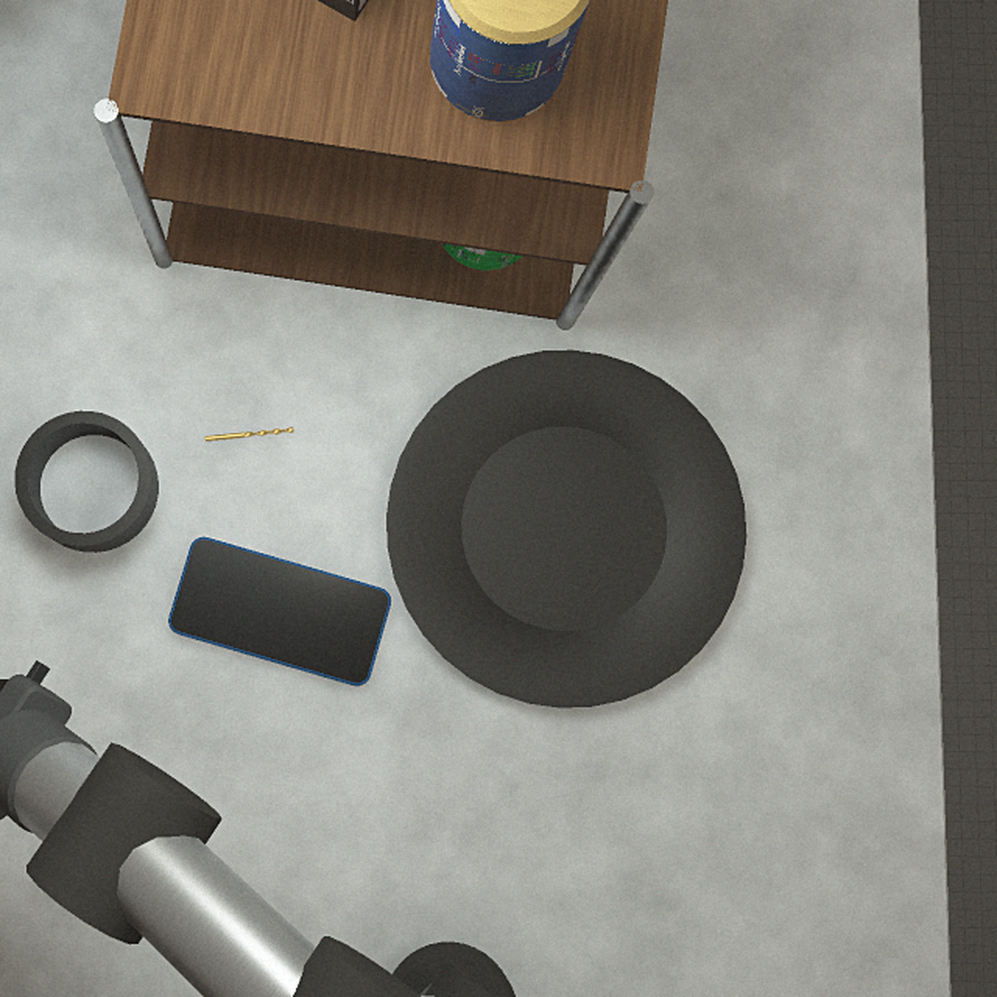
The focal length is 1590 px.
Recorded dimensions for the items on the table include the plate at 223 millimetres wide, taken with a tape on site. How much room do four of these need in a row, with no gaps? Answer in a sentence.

It works out to 892 millimetres.

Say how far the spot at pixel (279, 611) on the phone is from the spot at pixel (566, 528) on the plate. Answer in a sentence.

It comes to 187 millimetres.

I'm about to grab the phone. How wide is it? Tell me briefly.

63 millimetres wide.

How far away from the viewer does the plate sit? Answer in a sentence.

The camera is 996 millimetres from the plate.

